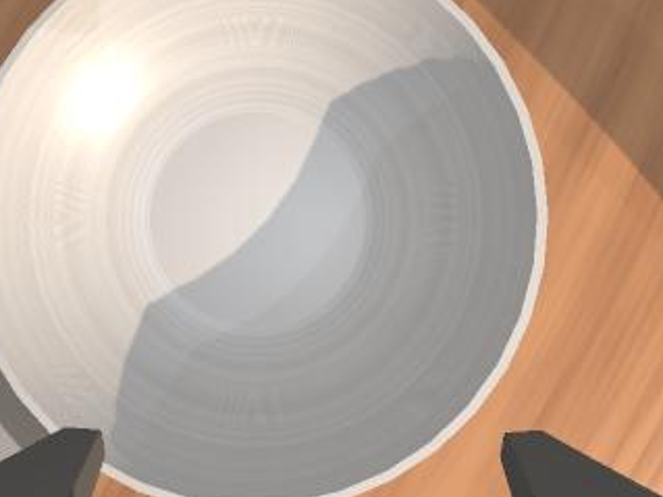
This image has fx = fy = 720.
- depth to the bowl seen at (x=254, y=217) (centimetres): 23.1
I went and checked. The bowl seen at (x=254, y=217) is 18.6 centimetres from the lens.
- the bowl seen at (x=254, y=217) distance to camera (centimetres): 18.6
